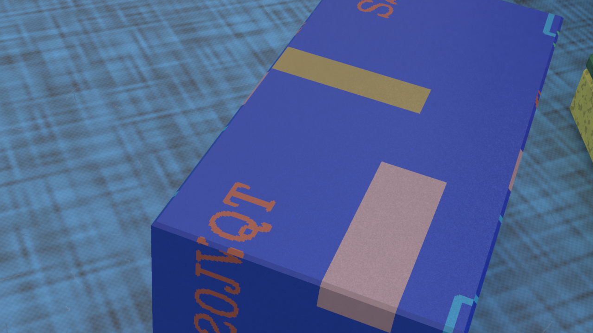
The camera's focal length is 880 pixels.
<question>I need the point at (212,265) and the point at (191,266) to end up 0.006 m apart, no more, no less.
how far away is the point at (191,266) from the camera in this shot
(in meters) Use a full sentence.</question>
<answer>The depth of the point at (191,266) is 0.182 m.</answer>
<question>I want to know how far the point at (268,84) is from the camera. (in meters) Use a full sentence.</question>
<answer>The point at (268,84) has a depth from the camera of 0.218 m.</answer>
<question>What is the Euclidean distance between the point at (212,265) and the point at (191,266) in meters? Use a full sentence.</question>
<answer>Measured point to point, the point at (212,265) and the point at (191,266) are 0.005 m apart.</answer>
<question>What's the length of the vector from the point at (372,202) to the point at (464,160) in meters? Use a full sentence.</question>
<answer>Between the point at (372,202) and the point at (464,160), the distance is 0.028 m.</answer>
